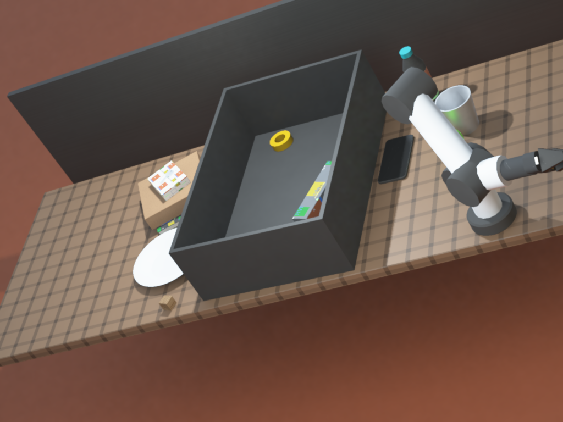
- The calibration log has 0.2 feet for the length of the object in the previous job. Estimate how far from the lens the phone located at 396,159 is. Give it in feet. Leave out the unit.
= 10.7
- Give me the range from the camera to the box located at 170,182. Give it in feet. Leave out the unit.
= 11.5
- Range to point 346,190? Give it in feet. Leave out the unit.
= 10.2
